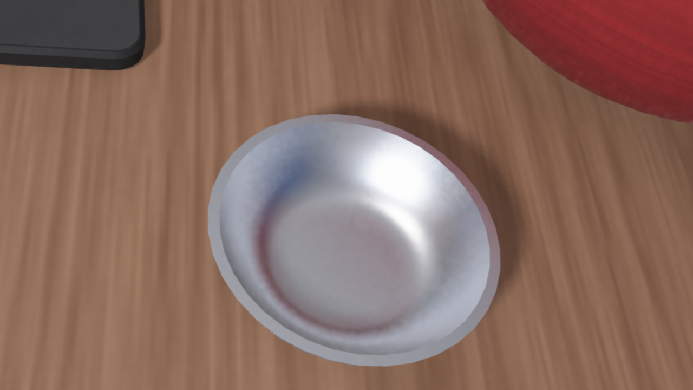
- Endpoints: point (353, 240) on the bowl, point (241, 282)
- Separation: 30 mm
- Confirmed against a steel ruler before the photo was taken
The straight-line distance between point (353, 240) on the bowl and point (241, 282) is 30 mm.
